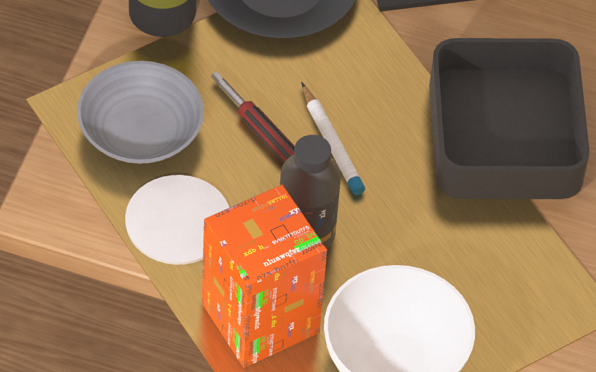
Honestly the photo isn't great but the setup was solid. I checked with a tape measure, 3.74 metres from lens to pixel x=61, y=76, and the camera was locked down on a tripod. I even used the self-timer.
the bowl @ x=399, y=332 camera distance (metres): 2.69
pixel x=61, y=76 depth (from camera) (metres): 3.74
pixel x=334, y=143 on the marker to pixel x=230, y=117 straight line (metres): 0.11
